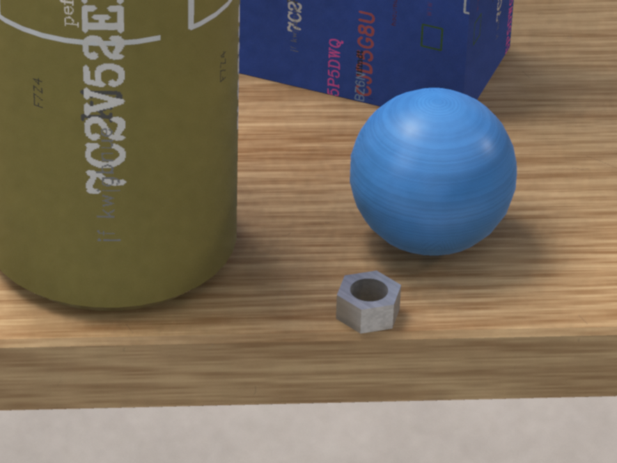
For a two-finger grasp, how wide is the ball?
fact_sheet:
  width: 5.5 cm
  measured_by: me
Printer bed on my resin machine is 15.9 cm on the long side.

5.5 cm

